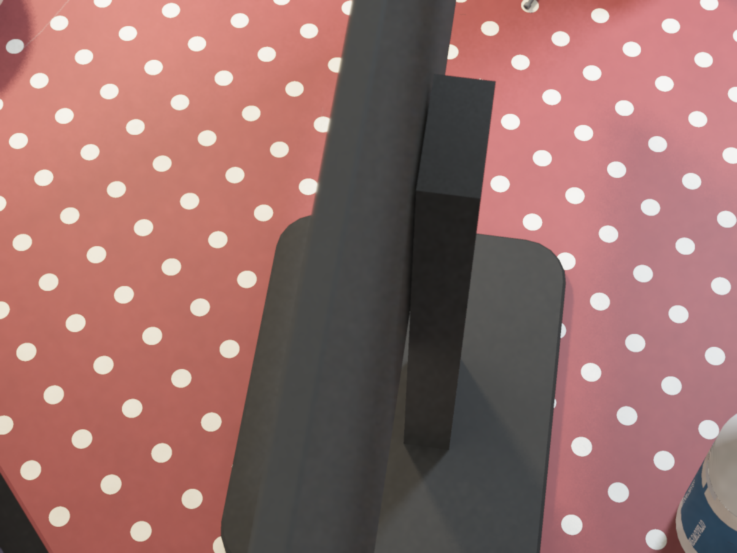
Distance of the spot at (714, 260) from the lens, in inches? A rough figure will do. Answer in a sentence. The camera sees the spot at (714, 260) at a depth of 34 inches.
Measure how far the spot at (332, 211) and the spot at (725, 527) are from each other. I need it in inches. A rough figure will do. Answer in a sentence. The vector from the spot at (332, 211) to the spot at (725, 527) has a length of 19 inches.
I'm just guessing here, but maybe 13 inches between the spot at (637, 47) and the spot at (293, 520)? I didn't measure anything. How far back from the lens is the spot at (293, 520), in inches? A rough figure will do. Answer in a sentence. Seen from the camera, the spot at (293, 520) lies at a depth of 11 inches.
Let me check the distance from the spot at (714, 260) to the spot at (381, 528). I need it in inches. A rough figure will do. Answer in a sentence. Measured in 3D, the distance from the spot at (714, 260) to the spot at (381, 528) is 10 inches.
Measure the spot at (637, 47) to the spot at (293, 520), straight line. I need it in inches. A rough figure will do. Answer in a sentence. The segment joining the spot at (637, 47) and the spot at (293, 520) has a length of 28 inches.
